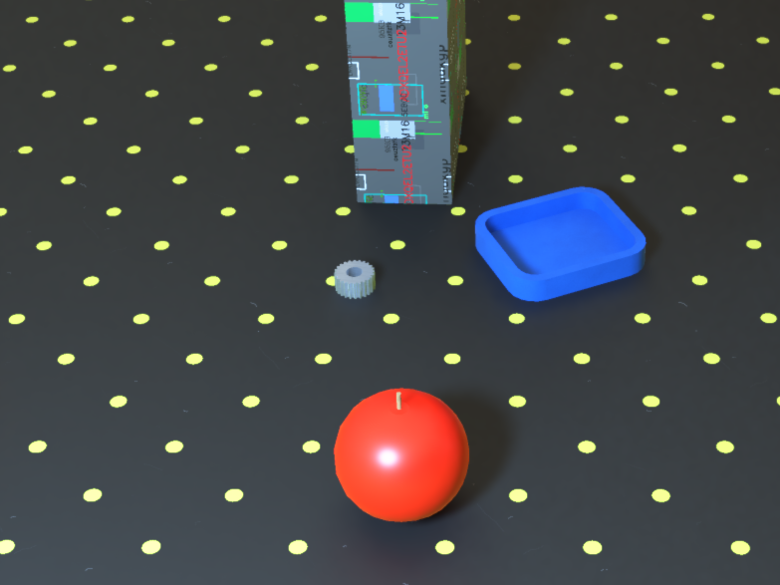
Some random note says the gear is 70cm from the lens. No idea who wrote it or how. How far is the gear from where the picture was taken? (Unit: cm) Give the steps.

True size ~ 2.5 cm
Opposite edges: (335, 279), (375, 279)
Size in pixels = 375 - 335 = 40 px
Focal length ~ 1700 px
Depth = focal length * true size / size in pixels = 1700 * 2.5 / 40 = 106.2 cm
